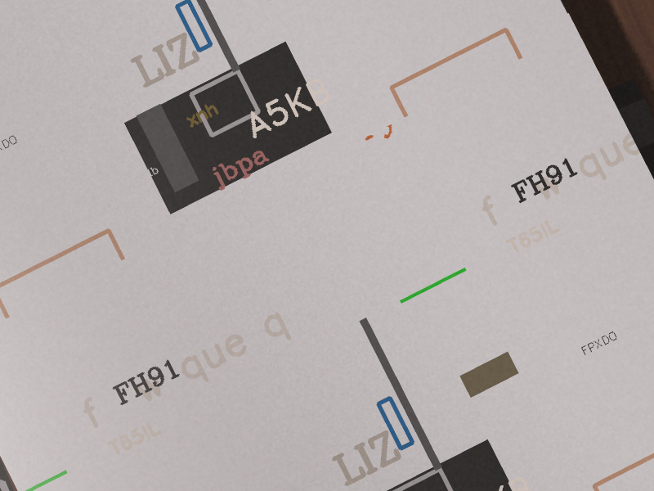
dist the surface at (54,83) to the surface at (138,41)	0.8 inches.
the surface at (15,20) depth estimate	26 inches.
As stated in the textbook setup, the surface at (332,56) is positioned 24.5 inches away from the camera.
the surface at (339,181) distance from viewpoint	24.4 inches.
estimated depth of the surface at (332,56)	24.5 inches.
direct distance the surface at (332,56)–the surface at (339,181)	1.1 inches.
